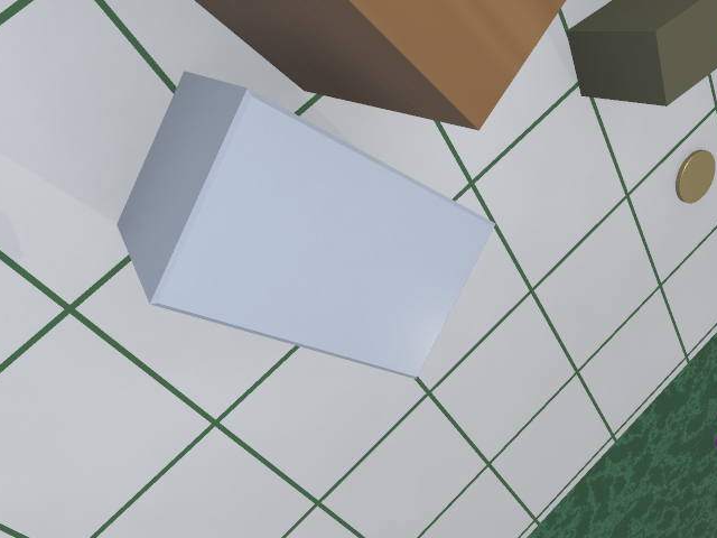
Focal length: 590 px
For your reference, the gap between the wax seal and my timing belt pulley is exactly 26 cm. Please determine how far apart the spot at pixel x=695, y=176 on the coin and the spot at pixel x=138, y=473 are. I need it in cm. 20.6
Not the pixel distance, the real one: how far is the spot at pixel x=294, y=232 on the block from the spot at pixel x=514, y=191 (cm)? 10
